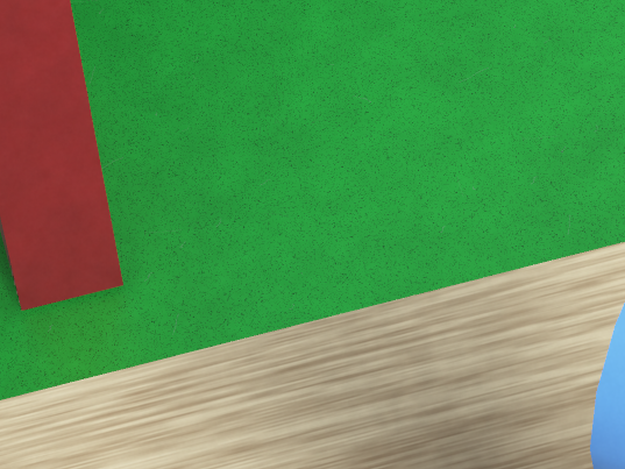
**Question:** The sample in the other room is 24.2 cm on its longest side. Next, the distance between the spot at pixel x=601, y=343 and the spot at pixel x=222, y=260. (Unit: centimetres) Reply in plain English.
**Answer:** Approximately 136.9 cm.

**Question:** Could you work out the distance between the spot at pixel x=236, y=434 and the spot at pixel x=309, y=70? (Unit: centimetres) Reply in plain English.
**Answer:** Close to 156.5 cm.

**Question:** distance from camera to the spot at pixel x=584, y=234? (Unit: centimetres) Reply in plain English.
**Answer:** About 209.8 cm.

